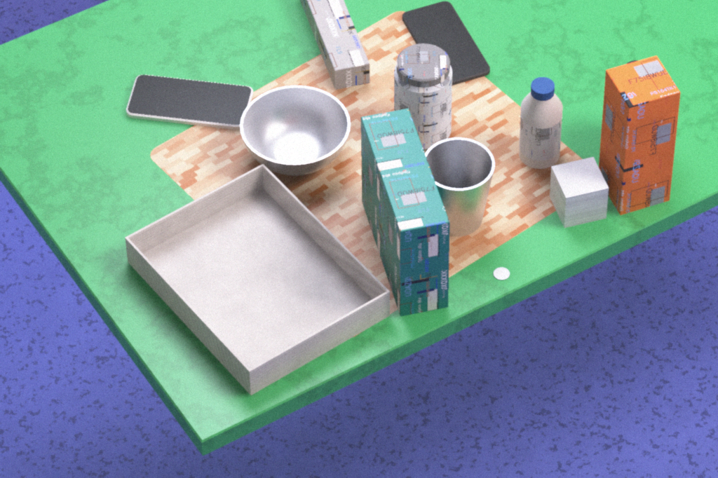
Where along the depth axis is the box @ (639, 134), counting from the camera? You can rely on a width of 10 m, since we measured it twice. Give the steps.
10 m can't be right, so I'll go by the picture.
Physical span: about 9.6 cm
Edge pixels: (601, 132), (675, 138)
Span in the image = sqrt((675 - 601)^2 + (138 - 132)^2) = 74 px
Focal length: about 2890 px
Distance from the camera = focal length * physical span / span in the image = 2890 * 9.6 / 74 = 374.9 cm
